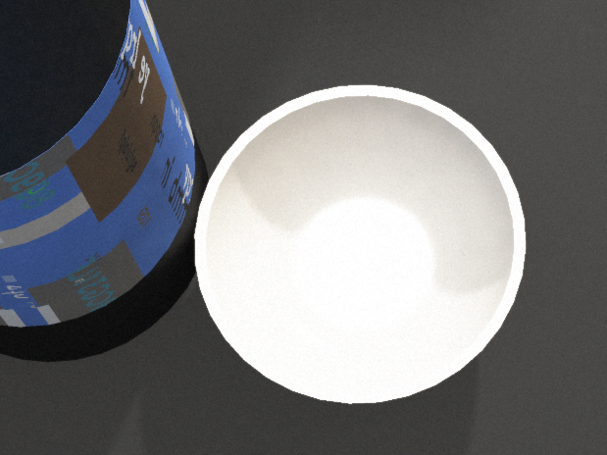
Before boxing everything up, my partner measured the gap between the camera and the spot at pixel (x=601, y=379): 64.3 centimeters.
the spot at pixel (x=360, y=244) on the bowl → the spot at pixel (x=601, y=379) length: 7.9 centimeters
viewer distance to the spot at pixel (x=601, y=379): 64.3 centimeters
